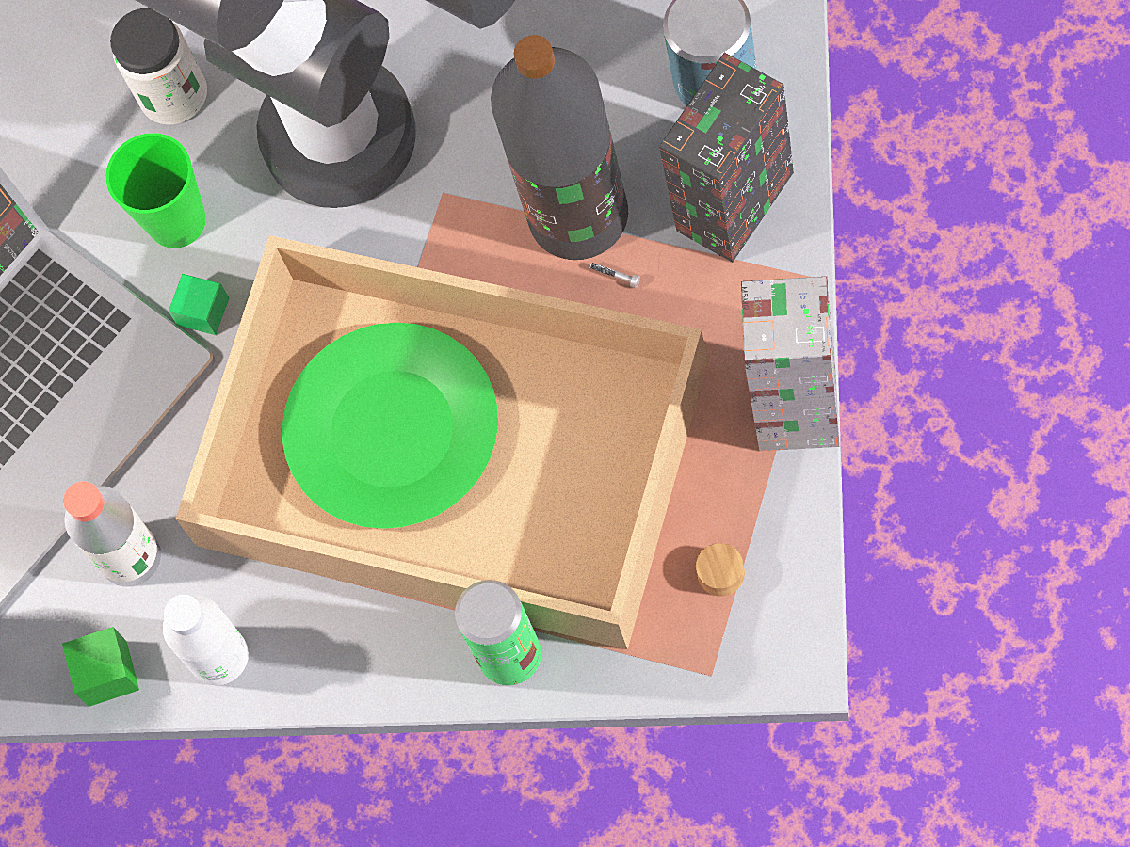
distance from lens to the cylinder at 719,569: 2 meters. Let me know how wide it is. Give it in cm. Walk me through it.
Depth ≈ 200.0 cm (from the question)
Edge pixels: (697, 575), (742, 563)
Span in the image = √((742 − 697)² + (575 − 563)²) = 47 px
Focal length ≈ 3060 px
Real span = depth × span in the image ÷ focal length = 200.0 × 47 ÷ 3060 = 3.1 cm
